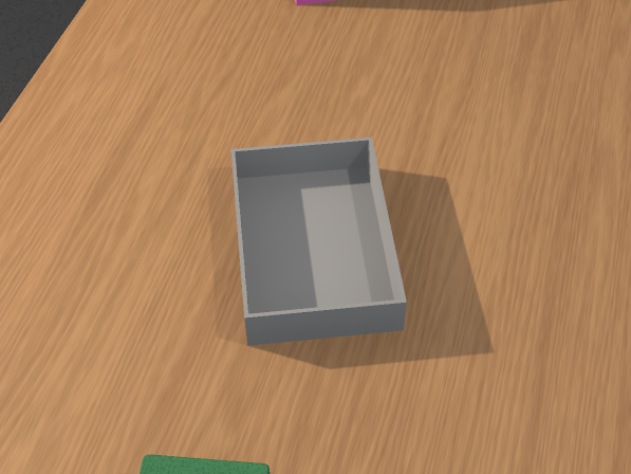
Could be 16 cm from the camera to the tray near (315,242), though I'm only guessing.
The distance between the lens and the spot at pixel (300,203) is 64.3 cm.
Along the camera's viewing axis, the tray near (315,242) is 62.2 cm out.
